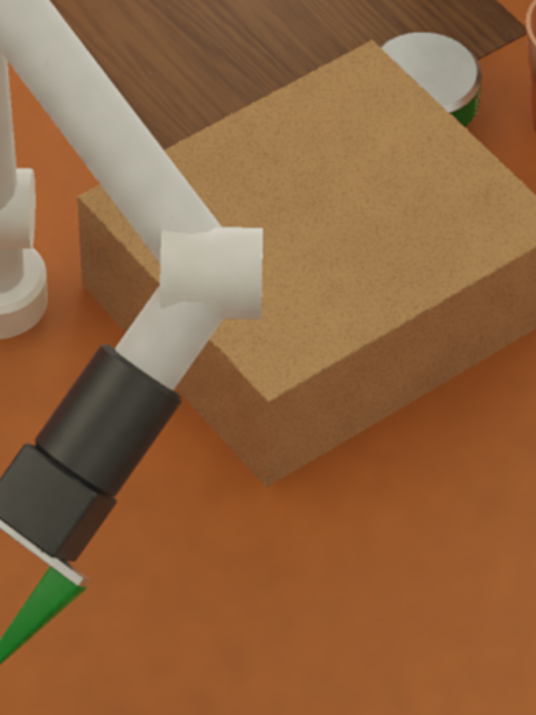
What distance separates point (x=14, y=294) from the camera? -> 2.11 m, roughly.
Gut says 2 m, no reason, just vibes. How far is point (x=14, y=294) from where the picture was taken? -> Estimated at 2.11 m.
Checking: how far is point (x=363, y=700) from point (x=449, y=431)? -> Straight line: 0.23 m.
